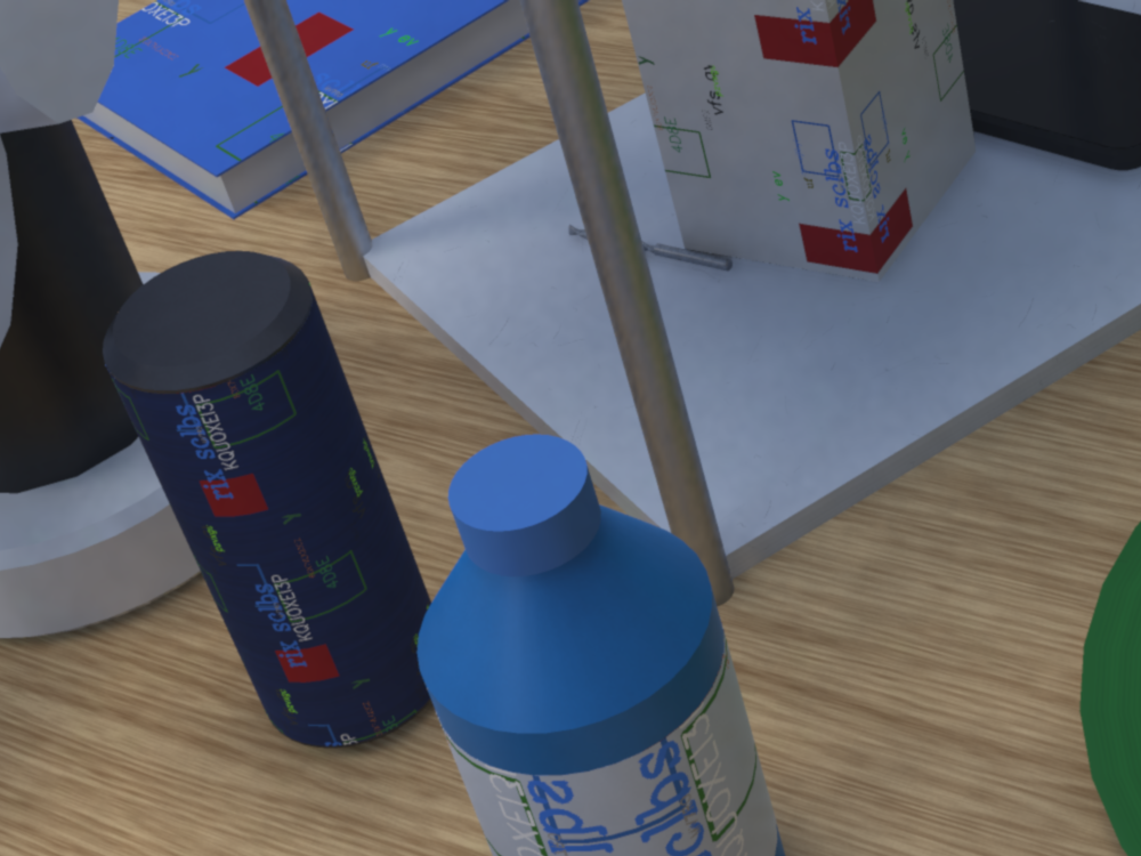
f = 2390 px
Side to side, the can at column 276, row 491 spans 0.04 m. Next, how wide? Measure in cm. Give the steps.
Physical size = 4.0 cm (as stated)
So the width is 4.0 cm.
